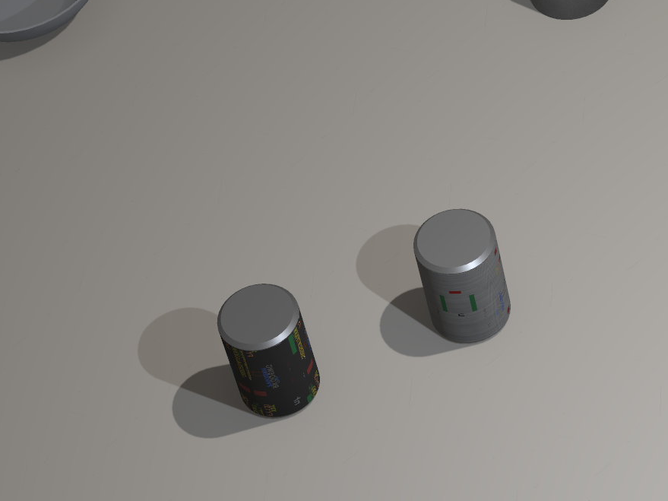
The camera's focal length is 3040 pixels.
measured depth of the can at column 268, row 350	8.8 feet
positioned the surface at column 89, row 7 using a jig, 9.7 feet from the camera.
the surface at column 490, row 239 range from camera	8.4 feet
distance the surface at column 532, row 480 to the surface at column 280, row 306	0.8 feet
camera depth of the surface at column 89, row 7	9.7 feet
